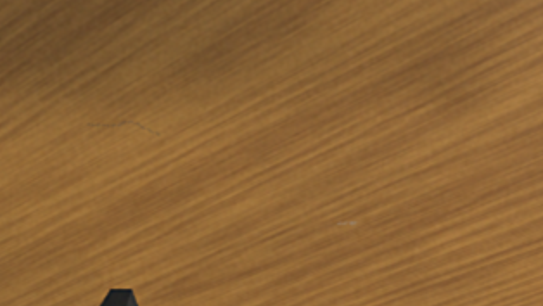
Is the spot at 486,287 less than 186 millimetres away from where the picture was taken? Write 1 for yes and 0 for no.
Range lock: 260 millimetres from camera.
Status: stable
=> 0
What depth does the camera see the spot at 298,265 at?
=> 257 millimetres
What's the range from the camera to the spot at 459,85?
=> 189 millimetres
